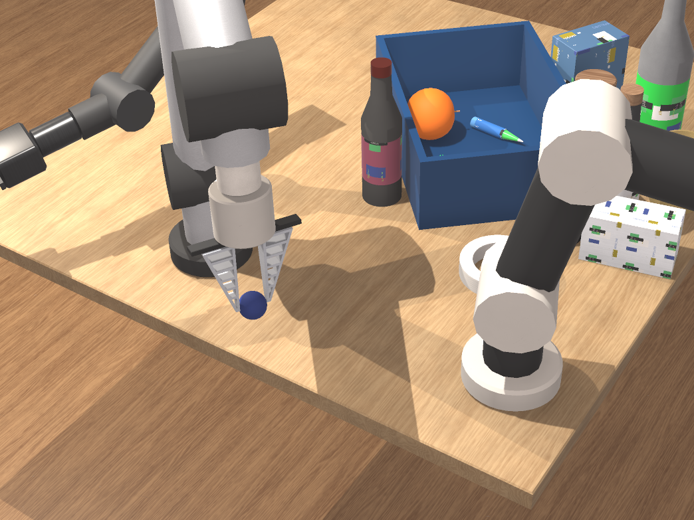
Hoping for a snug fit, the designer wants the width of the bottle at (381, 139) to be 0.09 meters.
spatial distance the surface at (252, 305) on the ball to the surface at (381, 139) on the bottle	0.49 meters.
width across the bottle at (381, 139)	0.06 meters.
